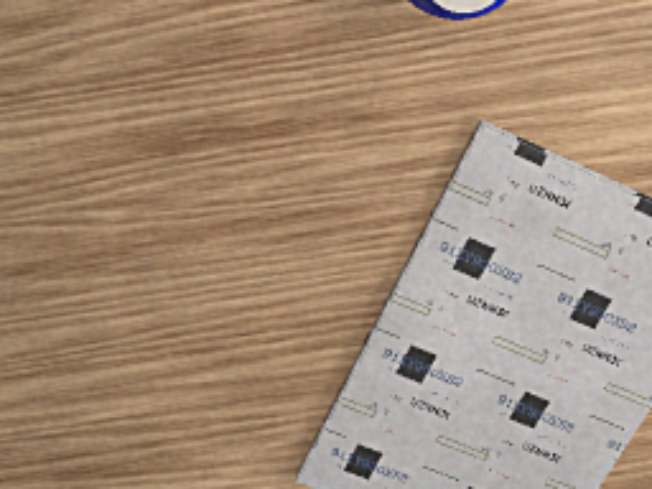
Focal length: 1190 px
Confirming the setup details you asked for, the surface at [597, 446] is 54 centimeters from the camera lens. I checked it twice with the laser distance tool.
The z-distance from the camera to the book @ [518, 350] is 52.1 centimeters.
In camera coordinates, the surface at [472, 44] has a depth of 47.5 centimeters.
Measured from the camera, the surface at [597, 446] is 54 centimeters away.
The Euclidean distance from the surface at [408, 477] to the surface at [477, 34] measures 20.9 centimeters.
